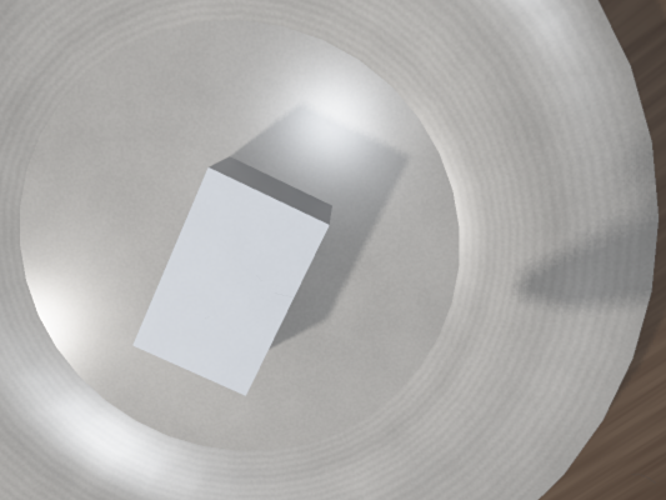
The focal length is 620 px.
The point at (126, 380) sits 17.2cm from the camera.
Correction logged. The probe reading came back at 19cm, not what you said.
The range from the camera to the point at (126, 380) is 19cm.
